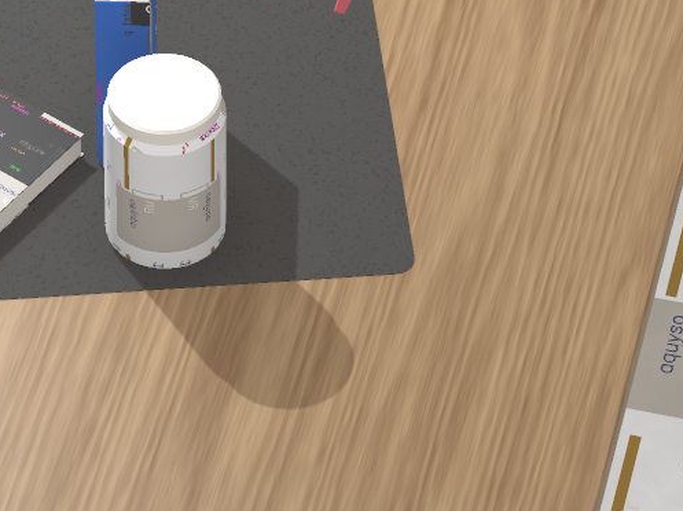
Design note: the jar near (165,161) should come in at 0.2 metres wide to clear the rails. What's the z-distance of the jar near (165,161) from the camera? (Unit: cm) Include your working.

Real size ≈ 8.5 cm
Edge pixels: (105, 161), (226, 161)
Size in the image = 226 - 105 = 121 px
Focal length ≈ 4710 px
Distance = focal length × real size / size in the image = 4710 × 8.5 / 121 = 330.9 cm
